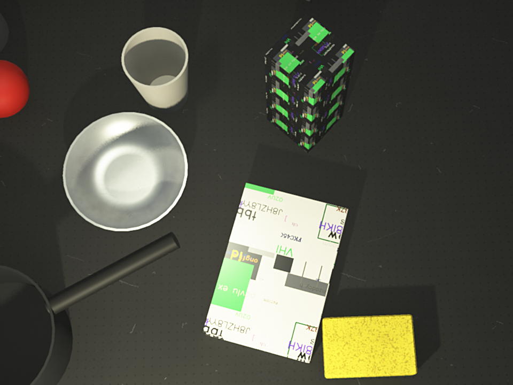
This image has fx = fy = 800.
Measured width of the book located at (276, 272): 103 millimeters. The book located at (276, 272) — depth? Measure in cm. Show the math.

Real span = 10.3 cm, as given
Endpoints: (224, 258), (328, 286)
Span in pixels = √((328 − 224)² + (286 − 258)²) = 108 px
Depth = focal length × real span ÷ span in pixels = 800 × 10.3 ÷ 108 = 76.3 cm
